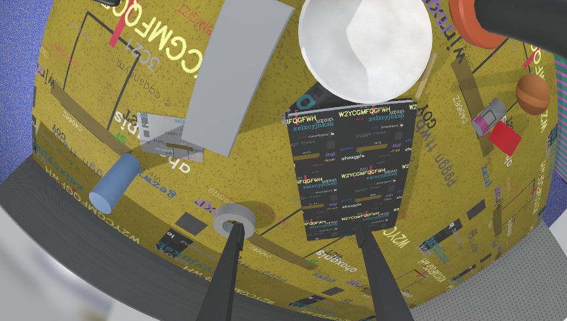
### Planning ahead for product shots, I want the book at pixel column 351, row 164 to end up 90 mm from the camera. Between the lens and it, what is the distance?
Relative to the camera, the book at pixel column 351, row 164 sits at a depth of 242 mm.

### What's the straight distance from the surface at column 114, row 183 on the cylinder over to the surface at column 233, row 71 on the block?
In the real scene, the surface at column 114, row 183 on the cylinder and the surface at column 233, row 71 on the block are separated by 192 mm, point to point.

